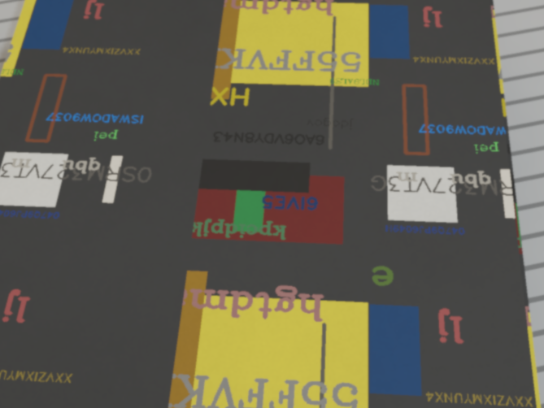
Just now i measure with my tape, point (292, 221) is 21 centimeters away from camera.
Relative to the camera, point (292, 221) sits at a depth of 21 centimeters.
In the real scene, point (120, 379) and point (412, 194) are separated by 7.6 centimeters, point to point.
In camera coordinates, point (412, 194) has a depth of 21.3 centimeters.
